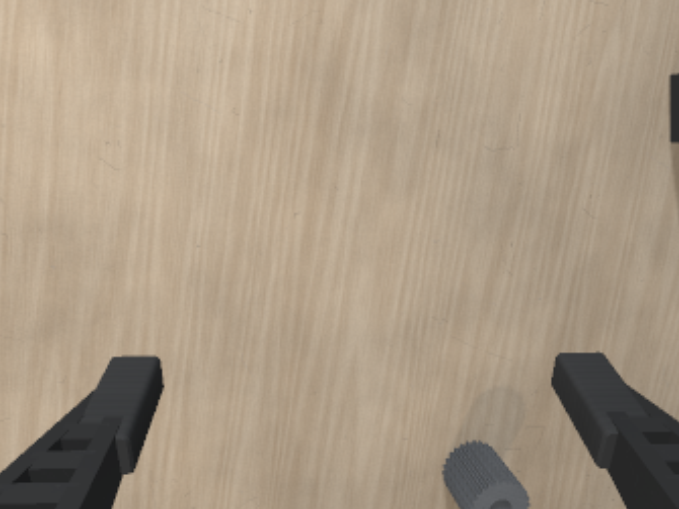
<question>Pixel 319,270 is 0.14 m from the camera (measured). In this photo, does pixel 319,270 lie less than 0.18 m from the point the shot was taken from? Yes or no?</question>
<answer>Yes.</answer>
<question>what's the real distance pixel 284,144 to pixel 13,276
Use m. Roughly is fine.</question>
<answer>0.07</answer>
